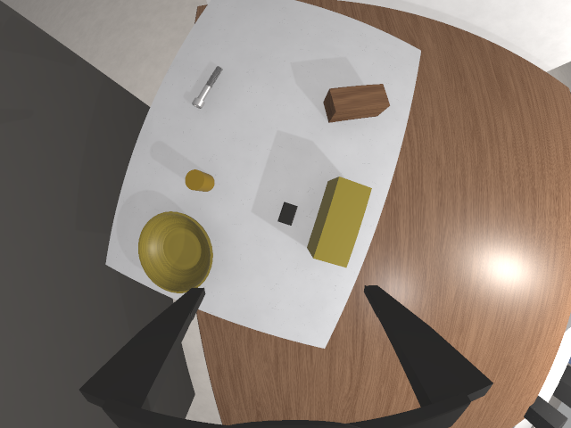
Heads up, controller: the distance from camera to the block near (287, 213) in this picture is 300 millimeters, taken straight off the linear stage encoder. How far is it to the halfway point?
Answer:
150 millimeters
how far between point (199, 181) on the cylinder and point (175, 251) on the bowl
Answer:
110 millimeters
